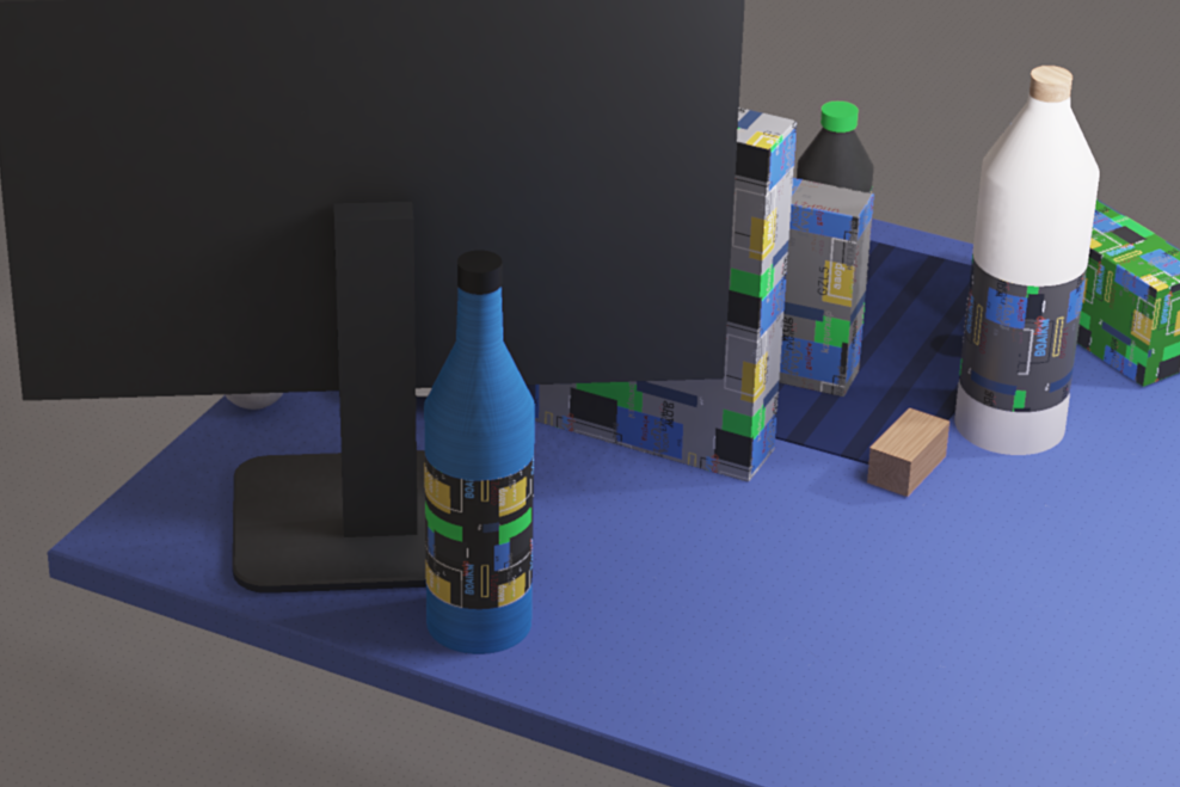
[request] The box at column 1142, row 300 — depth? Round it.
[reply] Approximately 2.4 m.
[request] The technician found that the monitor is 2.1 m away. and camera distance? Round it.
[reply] 2.1 m.
